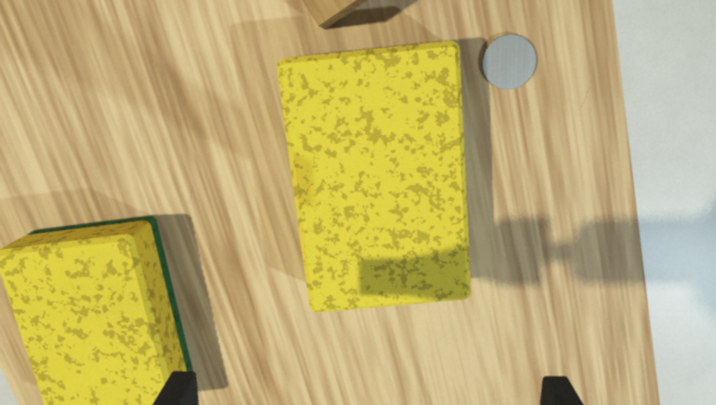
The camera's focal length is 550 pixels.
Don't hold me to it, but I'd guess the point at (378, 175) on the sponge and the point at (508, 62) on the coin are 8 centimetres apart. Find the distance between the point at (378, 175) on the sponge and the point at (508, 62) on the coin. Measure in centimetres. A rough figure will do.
7
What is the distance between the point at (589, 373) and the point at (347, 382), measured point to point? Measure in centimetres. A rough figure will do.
12
